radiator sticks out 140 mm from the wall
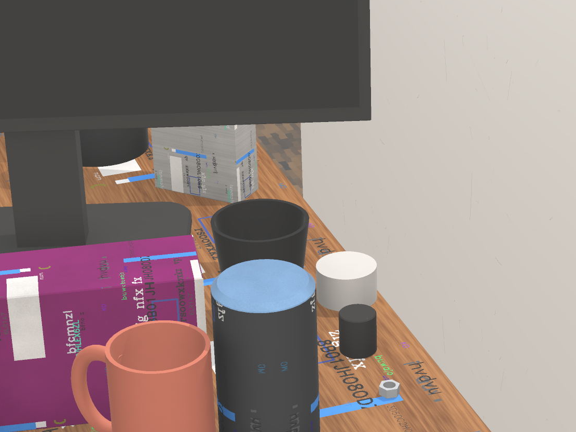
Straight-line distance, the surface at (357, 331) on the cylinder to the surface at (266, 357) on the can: 164 mm.
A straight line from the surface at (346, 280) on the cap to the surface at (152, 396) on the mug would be 276 mm long.
